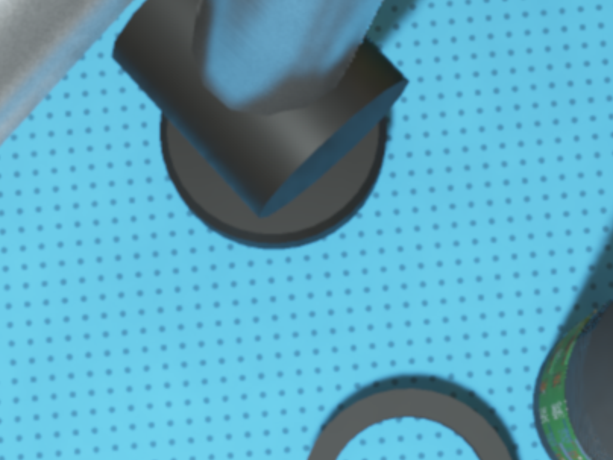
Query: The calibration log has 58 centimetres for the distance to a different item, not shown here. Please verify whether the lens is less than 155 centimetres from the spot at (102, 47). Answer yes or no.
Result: Yes.
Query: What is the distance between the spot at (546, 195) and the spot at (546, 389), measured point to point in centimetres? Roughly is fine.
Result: Just about 12 centimetres.
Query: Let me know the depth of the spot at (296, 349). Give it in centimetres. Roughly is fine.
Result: I'd estimate 104 centimetres.
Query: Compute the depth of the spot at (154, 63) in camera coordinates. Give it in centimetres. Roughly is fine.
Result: 85 centimetres.
